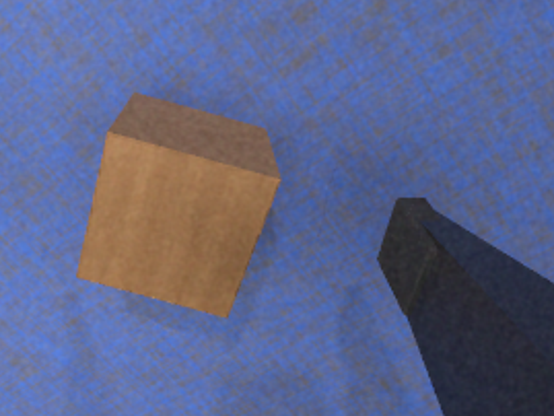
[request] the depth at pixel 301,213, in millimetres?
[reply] 194
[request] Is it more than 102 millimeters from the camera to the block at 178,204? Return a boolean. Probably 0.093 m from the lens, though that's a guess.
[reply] true
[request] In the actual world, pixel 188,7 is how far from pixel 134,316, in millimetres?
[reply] 126
